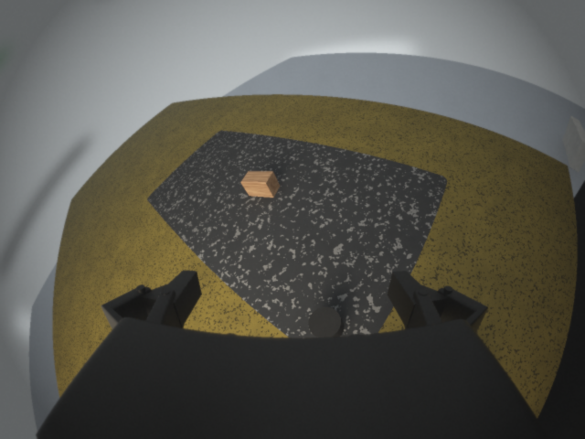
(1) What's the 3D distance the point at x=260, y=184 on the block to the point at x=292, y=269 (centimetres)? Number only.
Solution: 13.1
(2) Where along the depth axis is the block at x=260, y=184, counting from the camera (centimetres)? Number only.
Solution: 31.8
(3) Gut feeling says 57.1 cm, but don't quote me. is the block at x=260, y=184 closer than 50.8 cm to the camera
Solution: yes
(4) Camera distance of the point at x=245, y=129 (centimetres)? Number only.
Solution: 52.7
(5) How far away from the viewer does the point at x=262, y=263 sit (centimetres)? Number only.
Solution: 27
